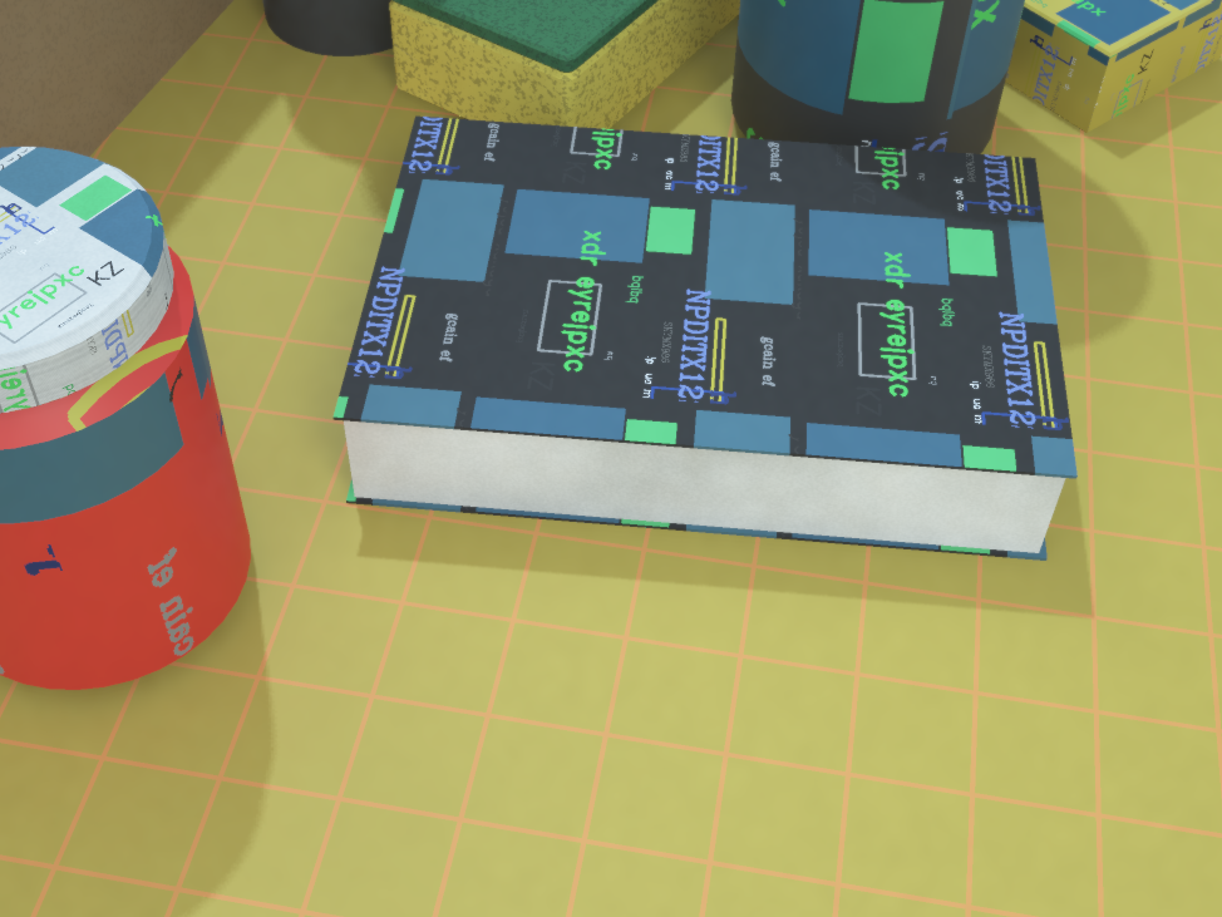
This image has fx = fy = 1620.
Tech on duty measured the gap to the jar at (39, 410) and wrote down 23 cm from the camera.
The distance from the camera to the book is 30.4 cm.
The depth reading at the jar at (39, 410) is 23 cm.
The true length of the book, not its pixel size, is 13.1 cm.
